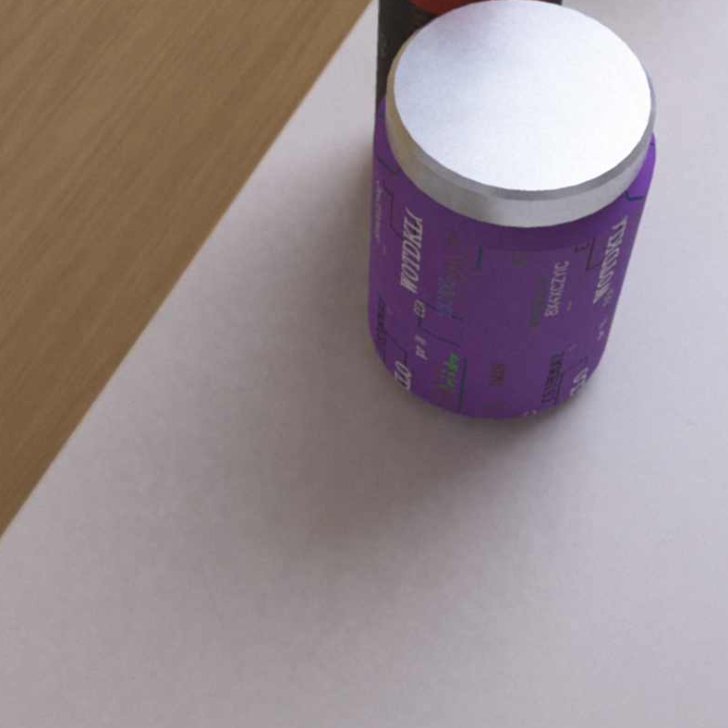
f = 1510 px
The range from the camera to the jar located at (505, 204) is 39.4 cm.
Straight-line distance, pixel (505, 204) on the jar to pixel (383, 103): 5.9 cm.
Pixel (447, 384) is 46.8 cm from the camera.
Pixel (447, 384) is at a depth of 46.8 cm.
